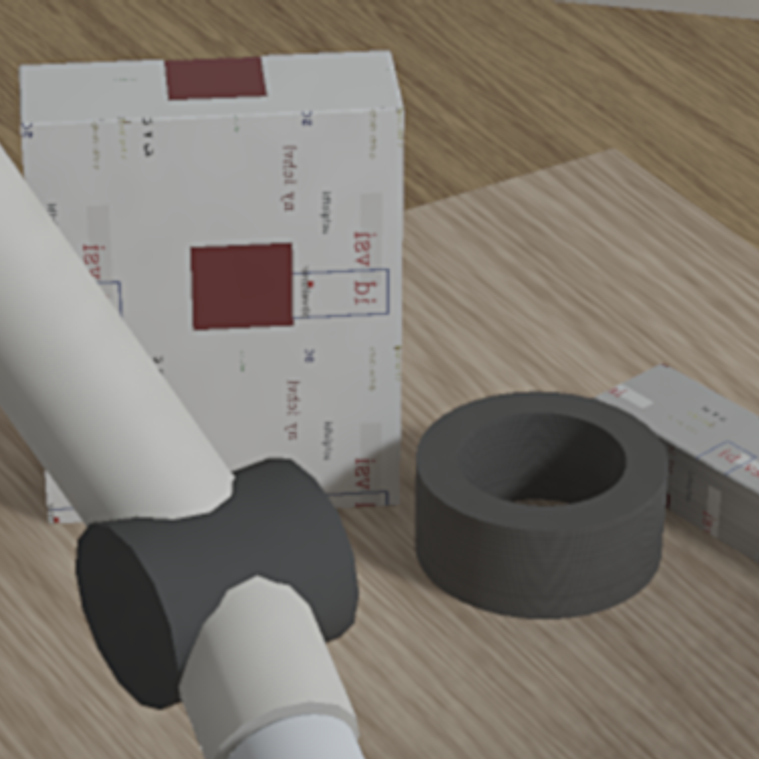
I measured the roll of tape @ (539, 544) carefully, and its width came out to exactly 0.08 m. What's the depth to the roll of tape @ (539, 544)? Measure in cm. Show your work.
Real span = 8.0 cm, as given
Opposite edges: (416, 505), (665, 505)
Span in the image = 665 - 416 = 249 px
Focal length ~ 3190 px
Distance from the camera = focal length * real span / span in the image = 3190 * 8.0 / 249 = 102.5 cm
